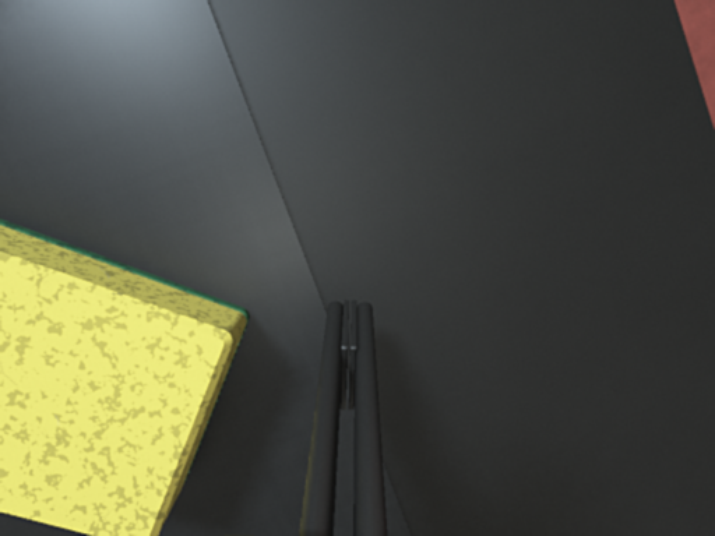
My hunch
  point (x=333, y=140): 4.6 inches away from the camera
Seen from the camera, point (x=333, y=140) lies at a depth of 5.4 inches.
